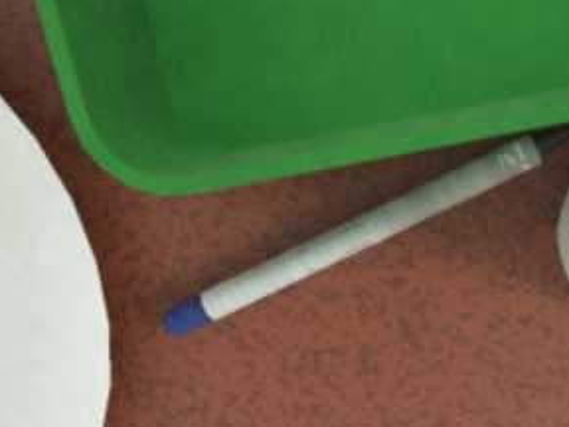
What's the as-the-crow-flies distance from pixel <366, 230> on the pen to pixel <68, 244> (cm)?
6.5 cm.
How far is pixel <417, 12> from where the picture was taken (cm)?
16.9 cm.
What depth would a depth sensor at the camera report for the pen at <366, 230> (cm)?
17.6 cm.
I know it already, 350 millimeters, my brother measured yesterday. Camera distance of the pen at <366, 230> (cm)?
35 cm.
